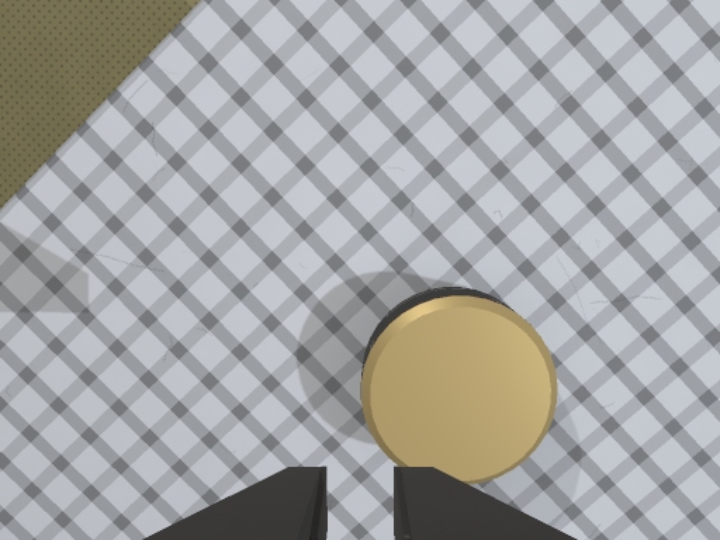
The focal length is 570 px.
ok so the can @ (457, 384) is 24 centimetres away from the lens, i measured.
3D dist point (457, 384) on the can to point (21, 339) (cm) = 20.9
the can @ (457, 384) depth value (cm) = 24
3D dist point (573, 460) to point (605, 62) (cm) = 18.6
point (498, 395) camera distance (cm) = 24
